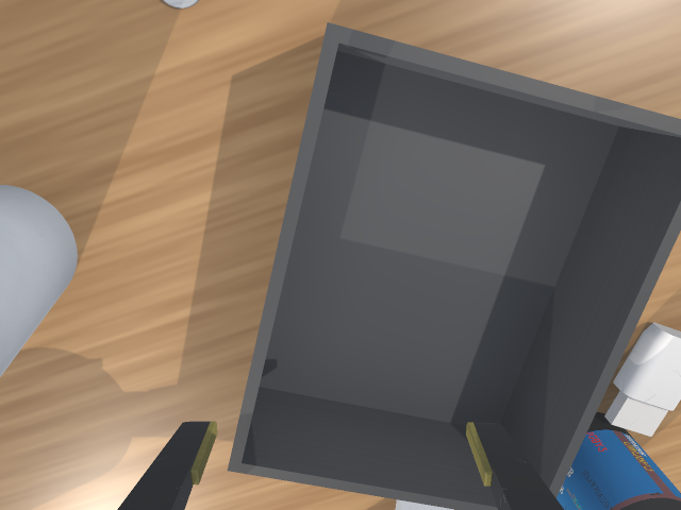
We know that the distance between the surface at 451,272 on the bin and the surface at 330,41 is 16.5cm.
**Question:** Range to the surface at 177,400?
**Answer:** The camera is 35.5cm from the surface at 177,400.

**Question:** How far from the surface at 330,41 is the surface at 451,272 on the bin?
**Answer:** That's given as 16.5cm.

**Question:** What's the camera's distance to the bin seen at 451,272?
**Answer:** Depth: 32.9cm.

